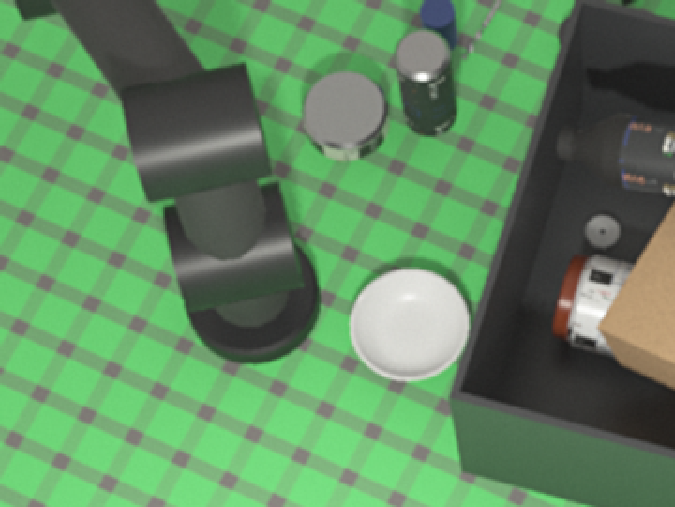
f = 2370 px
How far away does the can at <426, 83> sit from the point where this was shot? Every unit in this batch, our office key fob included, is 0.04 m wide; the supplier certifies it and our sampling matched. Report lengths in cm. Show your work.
True span ≈ 5.0 cm
Edge pixels: (401, 87), (452, 79)
Span in pixels = sqrt((452 - 401)^2 + (87 - 79)^2) = 52 px
Depth = focal length * true span / span in pixels = 2370 * 5.0 / 52 = 227.9 cm
